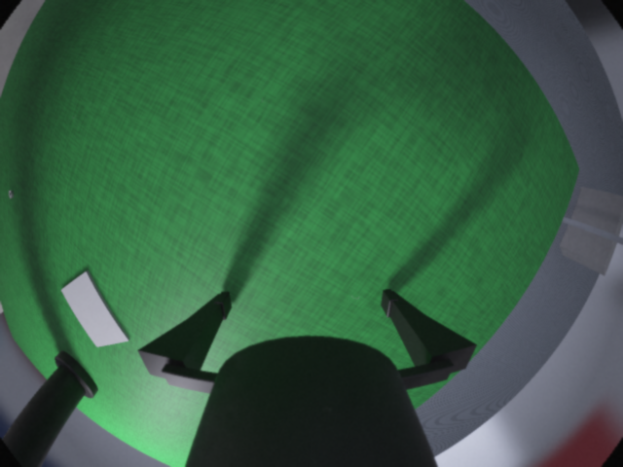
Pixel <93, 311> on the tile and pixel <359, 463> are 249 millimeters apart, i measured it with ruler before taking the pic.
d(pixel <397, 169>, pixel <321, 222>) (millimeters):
55
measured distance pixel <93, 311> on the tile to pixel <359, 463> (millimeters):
249
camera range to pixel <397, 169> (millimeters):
126
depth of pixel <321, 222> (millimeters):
133
